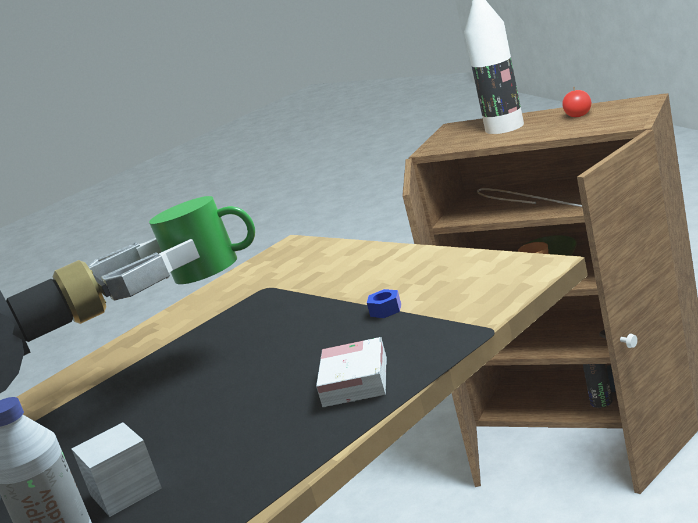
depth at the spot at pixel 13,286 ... 458.7 cm.
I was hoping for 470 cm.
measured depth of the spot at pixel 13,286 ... 458.7 cm.
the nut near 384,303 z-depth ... 125.9 cm.
